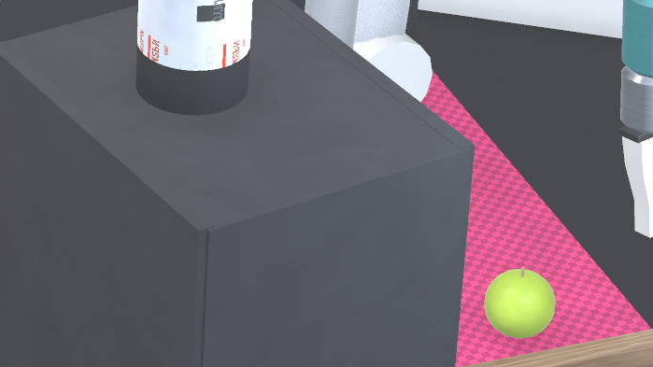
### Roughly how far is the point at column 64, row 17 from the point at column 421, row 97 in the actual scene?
0.42 meters

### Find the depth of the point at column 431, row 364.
2.91 meters

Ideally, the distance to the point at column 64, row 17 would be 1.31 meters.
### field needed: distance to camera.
3.77 meters

